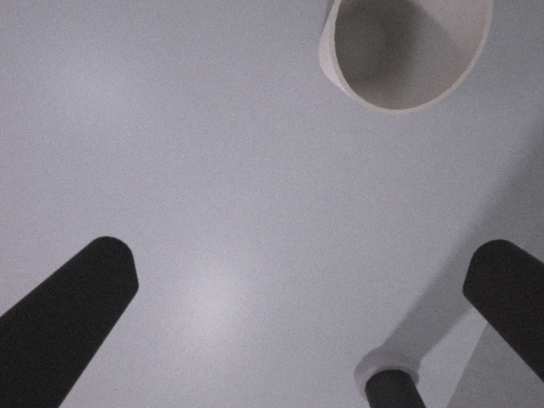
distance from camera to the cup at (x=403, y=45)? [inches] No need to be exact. Estimated at 9 inches.
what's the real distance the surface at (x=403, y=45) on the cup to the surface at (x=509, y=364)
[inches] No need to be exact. Roughly 71 inches.
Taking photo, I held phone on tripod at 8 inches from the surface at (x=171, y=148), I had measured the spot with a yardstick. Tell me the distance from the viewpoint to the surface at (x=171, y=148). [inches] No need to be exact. From what you told me, 8 inches.
